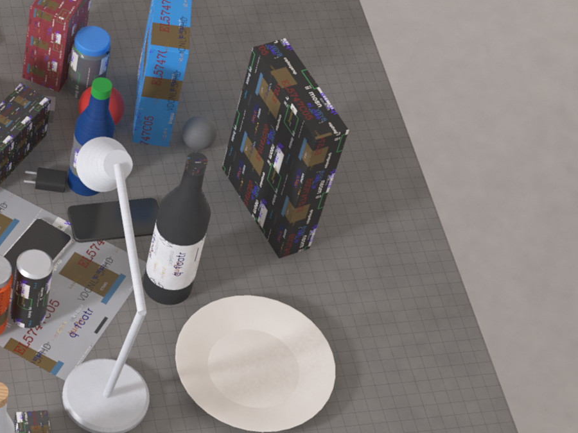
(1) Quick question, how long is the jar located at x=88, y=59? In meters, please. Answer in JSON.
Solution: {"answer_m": 0.11}
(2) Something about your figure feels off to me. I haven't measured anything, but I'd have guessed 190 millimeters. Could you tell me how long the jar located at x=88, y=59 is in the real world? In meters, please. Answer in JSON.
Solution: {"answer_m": 0.11}
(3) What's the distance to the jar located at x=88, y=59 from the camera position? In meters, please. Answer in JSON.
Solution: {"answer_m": 2.91}
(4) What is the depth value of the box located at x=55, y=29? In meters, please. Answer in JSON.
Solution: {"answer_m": 2.89}
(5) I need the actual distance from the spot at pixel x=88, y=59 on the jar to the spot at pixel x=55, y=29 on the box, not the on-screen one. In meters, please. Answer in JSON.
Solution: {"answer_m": 0.07}
